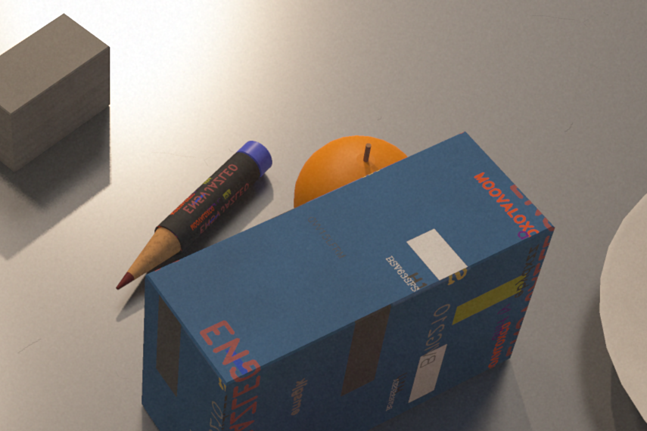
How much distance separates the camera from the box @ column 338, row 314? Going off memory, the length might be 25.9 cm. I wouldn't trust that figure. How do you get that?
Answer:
Actual size ≈ 18.8 cm
Edge pixels: (145, 409), (538, 210)
Size in the image = √((538 - 145)² + (409 - 210)²) = 441 px
Focal length ≈ 1660 px
Depth = focal length × actual size / size in the image = 1660 × 18.8 / 441 = 70.8 cm
